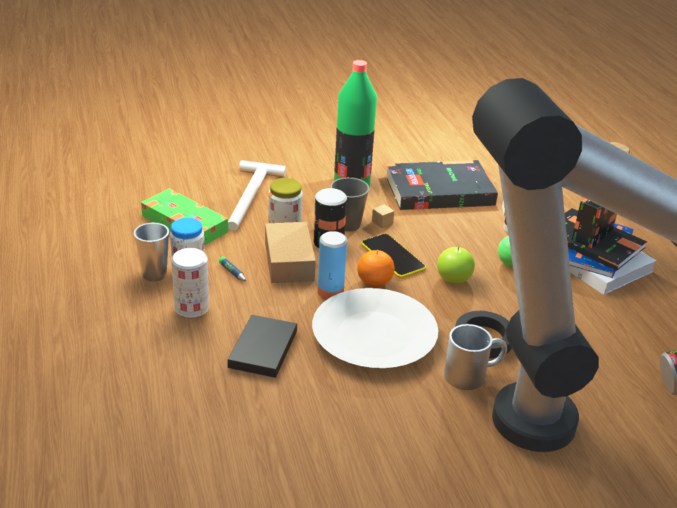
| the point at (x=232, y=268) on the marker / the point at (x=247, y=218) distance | 0.2 m |
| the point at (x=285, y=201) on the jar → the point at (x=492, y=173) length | 0.6 m |
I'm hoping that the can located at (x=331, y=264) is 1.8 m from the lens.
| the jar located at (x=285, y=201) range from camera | 1.9 m |
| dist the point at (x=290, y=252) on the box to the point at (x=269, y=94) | 0.9 m |
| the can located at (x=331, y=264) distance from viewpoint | 1.7 m |
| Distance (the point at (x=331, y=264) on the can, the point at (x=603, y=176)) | 0.6 m |
